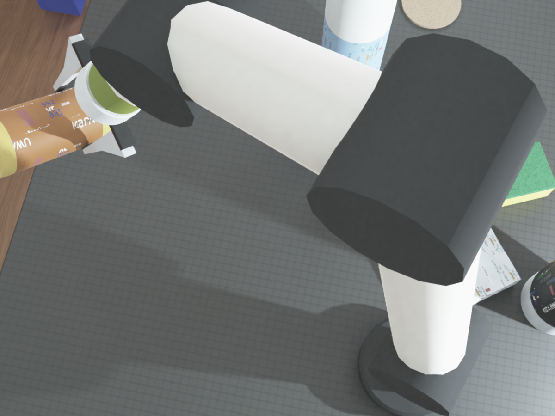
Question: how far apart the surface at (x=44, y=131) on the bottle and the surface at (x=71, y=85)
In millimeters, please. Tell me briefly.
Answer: My estimate is 392 mm.

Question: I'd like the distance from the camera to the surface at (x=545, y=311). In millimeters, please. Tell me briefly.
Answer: 923 mm.

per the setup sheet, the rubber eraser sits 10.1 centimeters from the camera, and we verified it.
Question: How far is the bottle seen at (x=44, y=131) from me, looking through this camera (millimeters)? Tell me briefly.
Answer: I'd estimate 736 mm.

